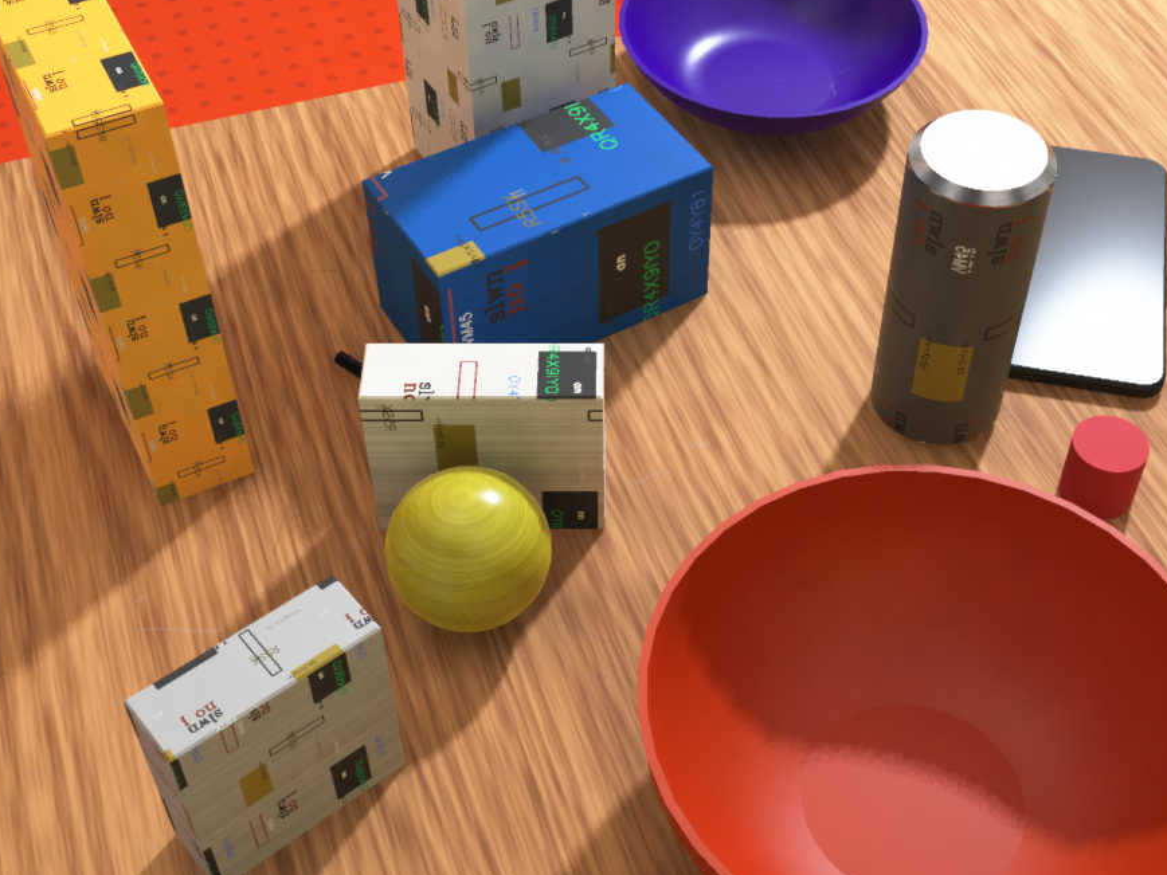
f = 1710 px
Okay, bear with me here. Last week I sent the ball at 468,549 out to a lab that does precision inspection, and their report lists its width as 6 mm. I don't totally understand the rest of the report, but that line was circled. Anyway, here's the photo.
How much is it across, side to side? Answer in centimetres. That 6 mm doesn't fit this picture. I'd estimate 6 cm.
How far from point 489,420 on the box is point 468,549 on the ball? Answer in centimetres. 5 cm
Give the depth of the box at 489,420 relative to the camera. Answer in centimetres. 62 cm
